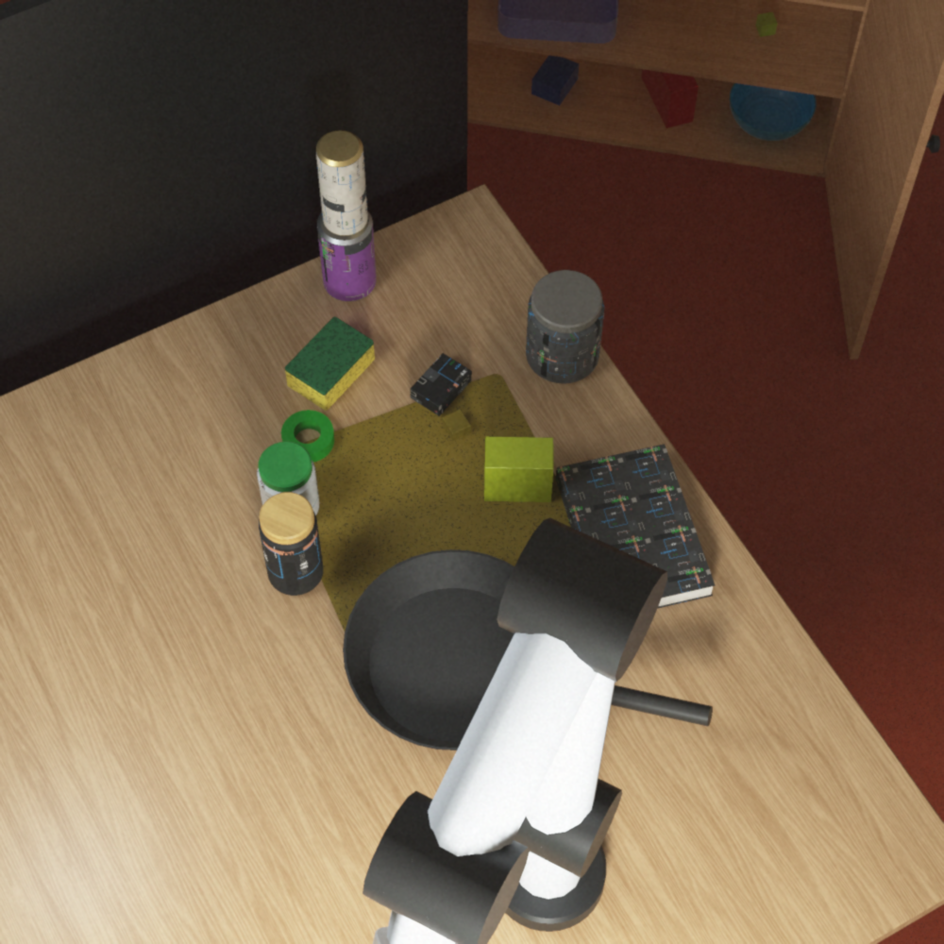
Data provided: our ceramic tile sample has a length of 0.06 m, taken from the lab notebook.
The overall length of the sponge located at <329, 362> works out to 0.1 m.
